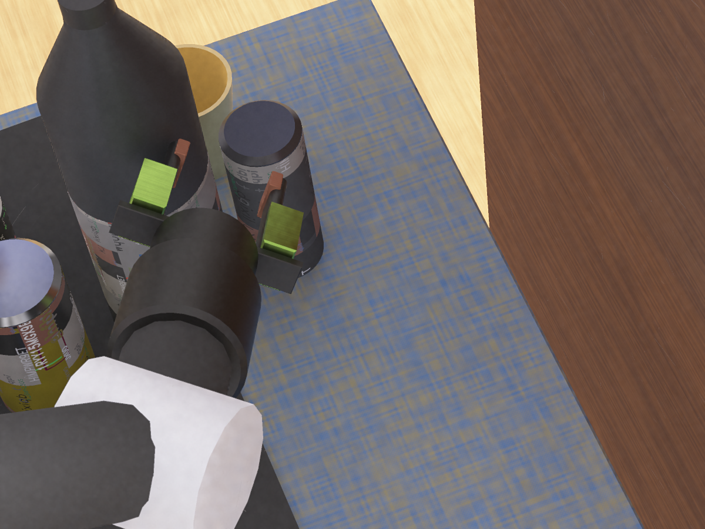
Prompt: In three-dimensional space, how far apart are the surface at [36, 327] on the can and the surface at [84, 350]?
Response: 0.068 metres

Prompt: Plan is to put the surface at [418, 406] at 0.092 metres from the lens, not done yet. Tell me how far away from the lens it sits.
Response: 1.272 metres

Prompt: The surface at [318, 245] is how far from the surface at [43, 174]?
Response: 0.218 metres

